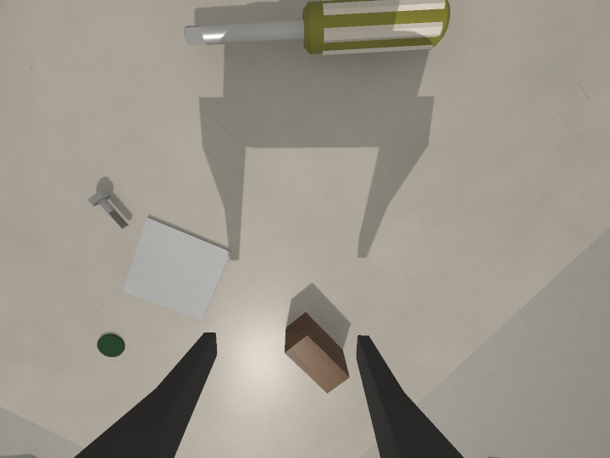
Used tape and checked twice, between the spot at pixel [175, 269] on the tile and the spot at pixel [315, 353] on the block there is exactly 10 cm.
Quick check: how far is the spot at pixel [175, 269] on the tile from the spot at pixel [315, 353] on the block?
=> 10 cm
